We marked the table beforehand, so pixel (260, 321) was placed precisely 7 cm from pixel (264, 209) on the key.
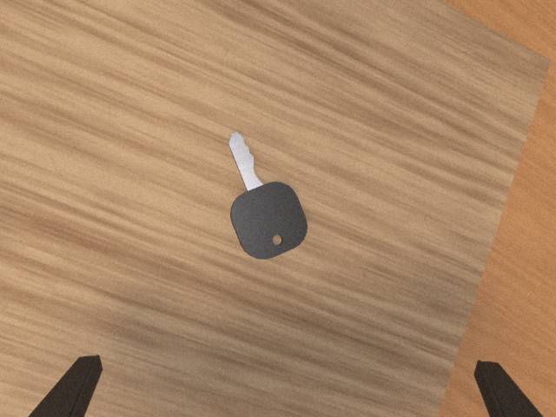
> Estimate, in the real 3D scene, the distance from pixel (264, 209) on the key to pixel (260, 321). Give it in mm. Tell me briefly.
70 mm, going by the figure you gave.
